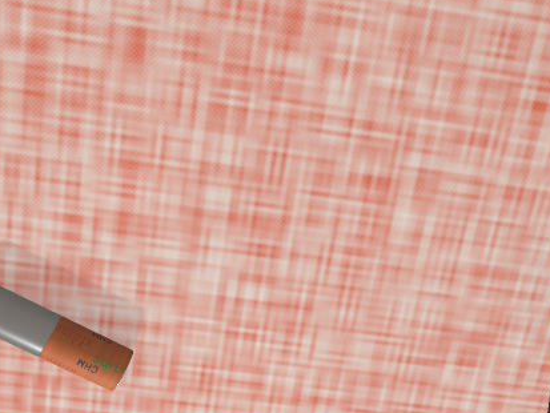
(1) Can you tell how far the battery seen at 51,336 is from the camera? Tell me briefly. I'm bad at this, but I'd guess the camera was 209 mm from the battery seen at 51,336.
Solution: Approximately 199 mm.
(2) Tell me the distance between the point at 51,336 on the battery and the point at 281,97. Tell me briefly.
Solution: About 104 mm apart.
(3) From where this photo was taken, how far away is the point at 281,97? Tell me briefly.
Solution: About 189 mm.
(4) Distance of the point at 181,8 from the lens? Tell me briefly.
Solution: Approximately 180 mm.
